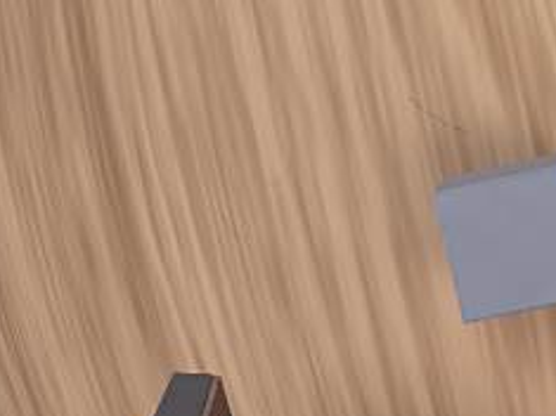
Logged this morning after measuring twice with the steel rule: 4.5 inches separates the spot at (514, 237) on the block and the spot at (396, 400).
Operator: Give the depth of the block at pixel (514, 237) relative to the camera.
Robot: The distance between the lens and the block at pixel (514, 237) is 8.3 inches.
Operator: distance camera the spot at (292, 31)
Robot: The range from the camera to the spot at (292, 31) is 10.9 inches.
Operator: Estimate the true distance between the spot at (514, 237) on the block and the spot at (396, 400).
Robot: Going straight from the spot at (514, 237) on the block to the spot at (396, 400) covers 4.5 inches.
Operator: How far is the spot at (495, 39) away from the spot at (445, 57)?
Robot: The vector from the spot at (495, 39) to the spot at (445, 57) has a length of 0.9 inches.
